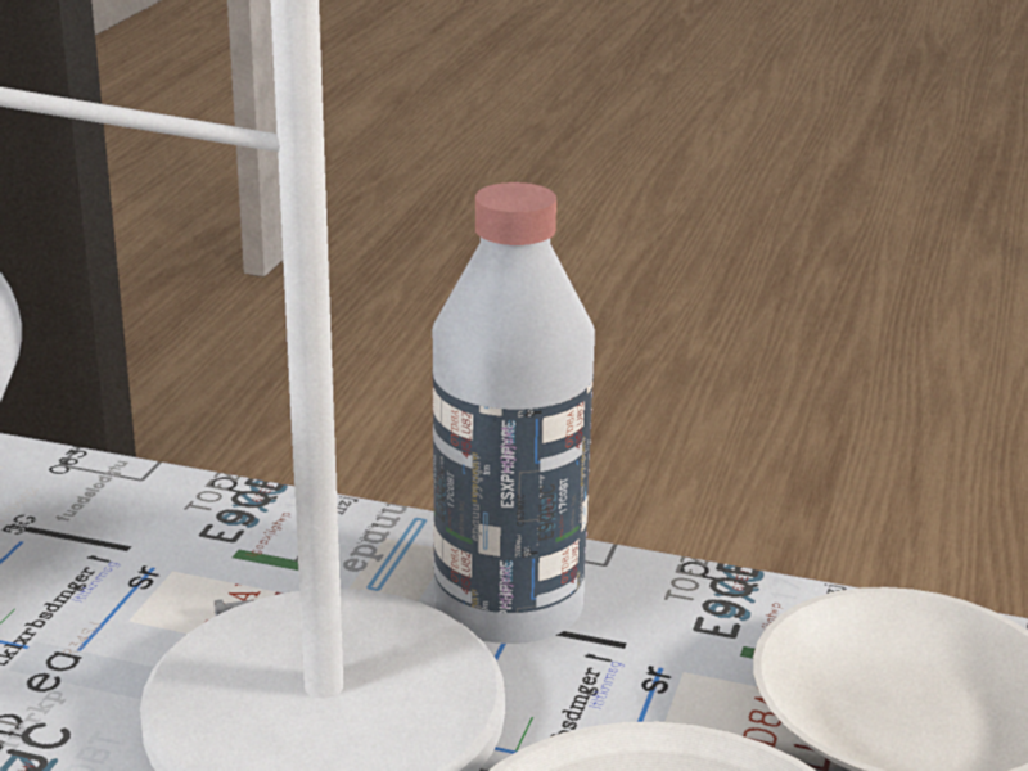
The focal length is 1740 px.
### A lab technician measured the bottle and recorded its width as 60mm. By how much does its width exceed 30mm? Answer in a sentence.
Going by the figure you gave, it's 30mm.

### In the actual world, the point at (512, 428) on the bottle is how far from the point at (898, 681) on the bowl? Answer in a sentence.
I get 180mm.

